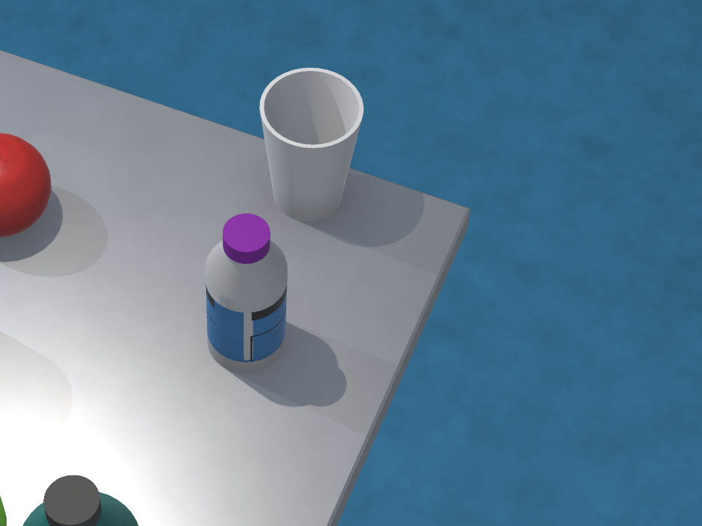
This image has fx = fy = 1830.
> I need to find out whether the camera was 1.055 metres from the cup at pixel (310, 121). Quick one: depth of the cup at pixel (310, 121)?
1.3 metres
